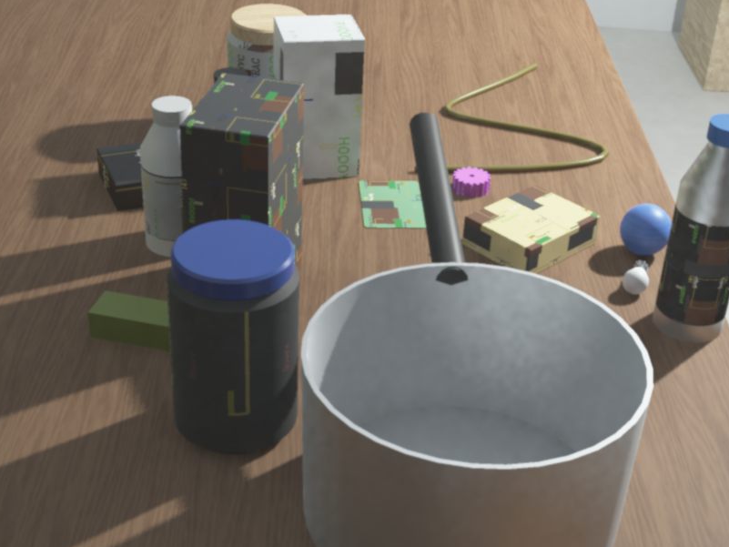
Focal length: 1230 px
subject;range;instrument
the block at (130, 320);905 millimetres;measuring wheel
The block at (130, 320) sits 905 millimetres from the camera.
